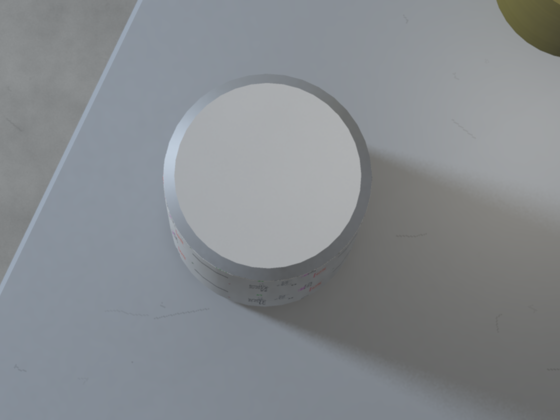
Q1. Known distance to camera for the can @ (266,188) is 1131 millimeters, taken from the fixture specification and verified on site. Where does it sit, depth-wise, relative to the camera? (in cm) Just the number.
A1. 113.1

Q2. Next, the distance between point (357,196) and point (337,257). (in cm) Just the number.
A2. 3.1

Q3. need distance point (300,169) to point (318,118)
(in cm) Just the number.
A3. 2.2

